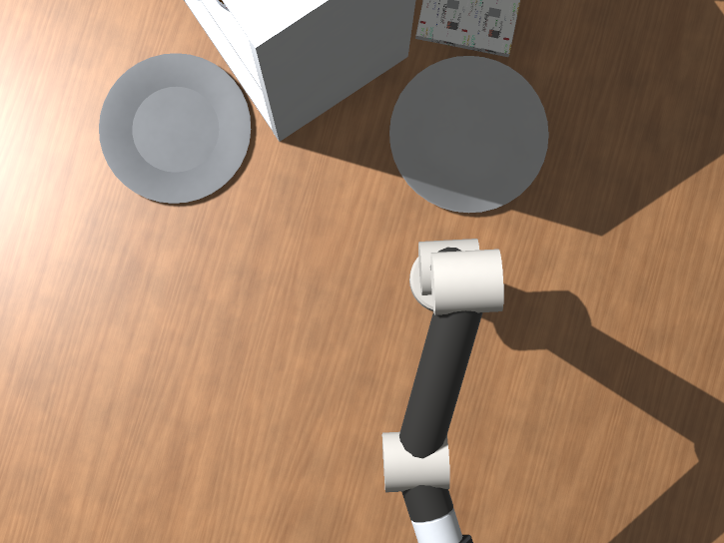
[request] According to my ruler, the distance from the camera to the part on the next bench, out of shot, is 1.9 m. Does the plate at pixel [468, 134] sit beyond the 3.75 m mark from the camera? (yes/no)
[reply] No
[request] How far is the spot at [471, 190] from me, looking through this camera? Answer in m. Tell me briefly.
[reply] 2.53 m from the camera.
